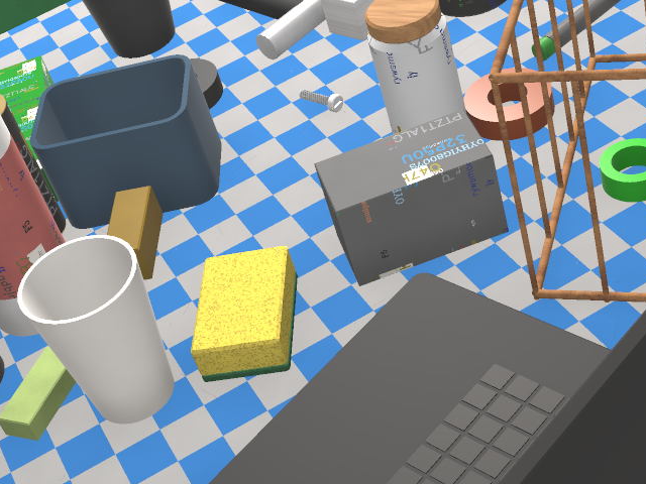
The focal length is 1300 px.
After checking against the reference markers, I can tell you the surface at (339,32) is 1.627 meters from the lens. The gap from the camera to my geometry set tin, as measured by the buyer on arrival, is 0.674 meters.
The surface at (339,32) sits 1.627 meters from the camera.
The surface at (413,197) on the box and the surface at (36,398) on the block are 0.408 meters apart.
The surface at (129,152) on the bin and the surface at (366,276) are 0.305 meters apart.
